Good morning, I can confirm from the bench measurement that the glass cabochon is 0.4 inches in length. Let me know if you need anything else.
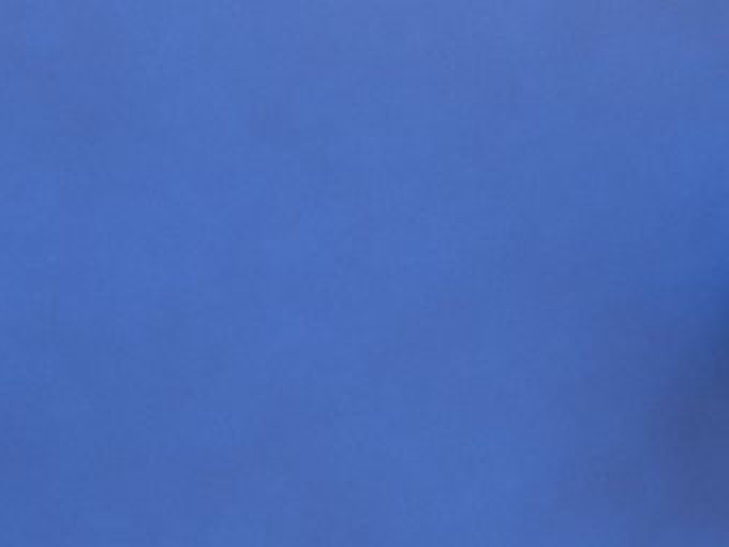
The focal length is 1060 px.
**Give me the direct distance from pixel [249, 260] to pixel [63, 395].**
About 2.6 inches apart.

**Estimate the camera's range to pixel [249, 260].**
Close to 11.3 inches.

